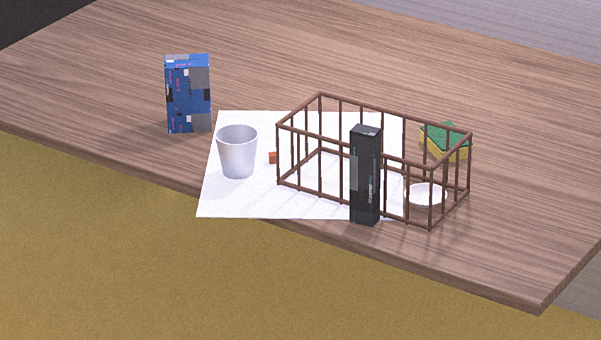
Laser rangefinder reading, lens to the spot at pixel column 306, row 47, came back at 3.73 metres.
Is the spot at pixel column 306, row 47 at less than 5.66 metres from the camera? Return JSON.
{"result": true}

